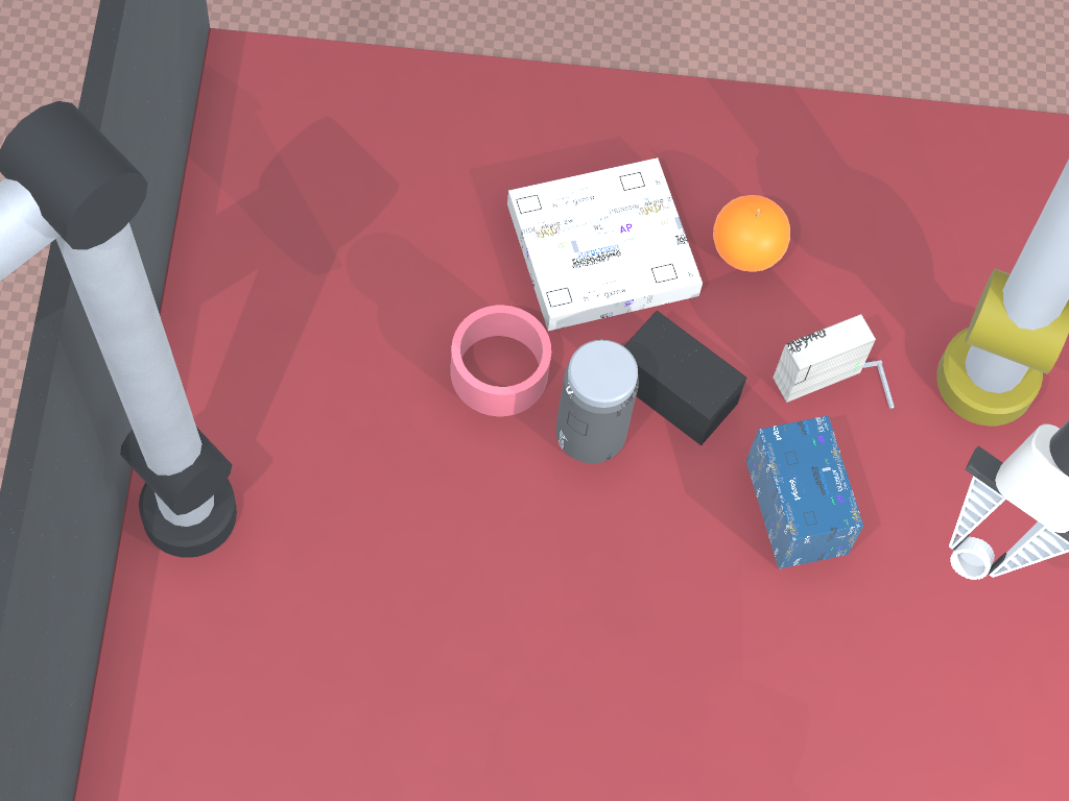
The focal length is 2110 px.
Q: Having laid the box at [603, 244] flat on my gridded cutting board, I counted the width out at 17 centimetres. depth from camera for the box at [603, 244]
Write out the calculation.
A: True size ≈ 17.0 cm (from the question)
Opposite edges: (526, 261), (681, 225)
Apparent size = √((681 - 526)² + (261 - 225)²) = 159 px
Depth = focal length × true size / apparent size = 2110 × 17.0 / 159 = 225.6 cm
